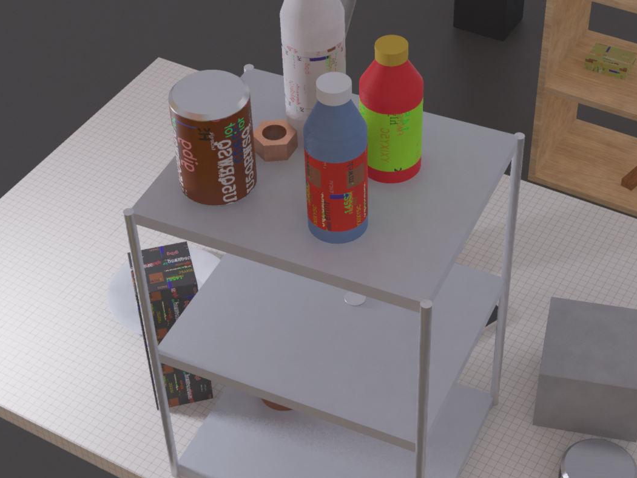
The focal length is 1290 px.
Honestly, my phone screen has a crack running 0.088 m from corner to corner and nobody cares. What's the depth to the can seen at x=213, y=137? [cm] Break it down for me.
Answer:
Real span ~ 12.6 cm
Edges: (205, 70), (224, 205)
Span in the image = sqrt((224 - 205)**2 + (205 - 70)**2) = 136 px
Distance = focal length * real span / span in the image = 1290 * 12.6 / 136 = 119.5 cm
